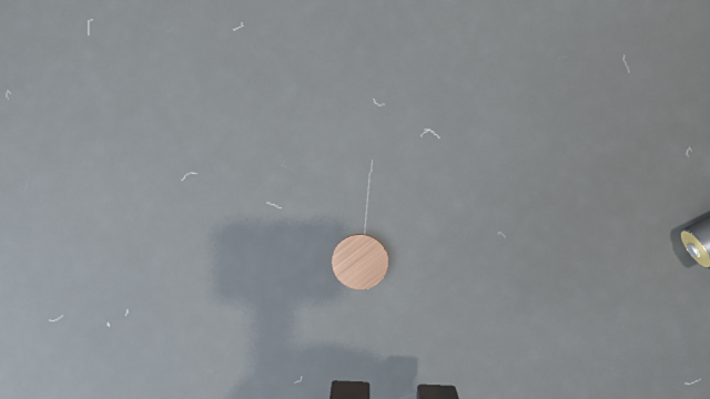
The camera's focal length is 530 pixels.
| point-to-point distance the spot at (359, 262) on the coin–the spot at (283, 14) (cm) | 8.4 |
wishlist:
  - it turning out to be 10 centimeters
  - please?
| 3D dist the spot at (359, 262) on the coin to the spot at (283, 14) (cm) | 8.4 |
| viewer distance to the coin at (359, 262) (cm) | 17.9 |
